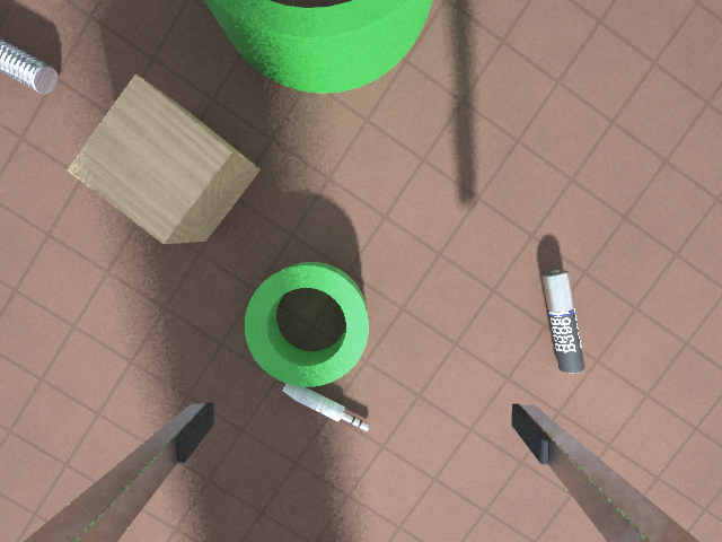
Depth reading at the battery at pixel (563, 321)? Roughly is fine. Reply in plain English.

Looks like 7 inches.

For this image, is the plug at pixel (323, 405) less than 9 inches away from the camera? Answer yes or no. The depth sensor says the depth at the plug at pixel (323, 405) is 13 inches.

No.

